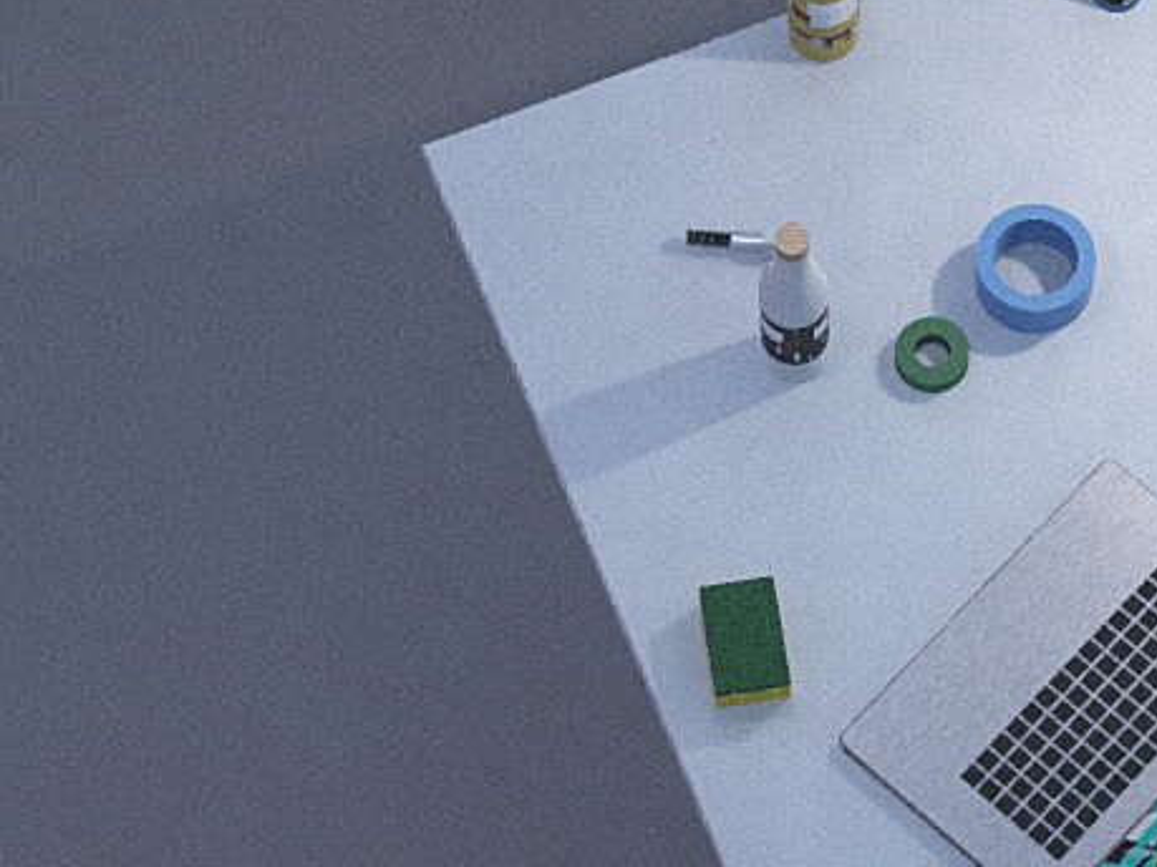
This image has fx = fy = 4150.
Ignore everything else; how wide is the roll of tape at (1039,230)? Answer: 11 cm
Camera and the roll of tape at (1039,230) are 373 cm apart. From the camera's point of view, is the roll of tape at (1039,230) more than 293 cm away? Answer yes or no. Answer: yes
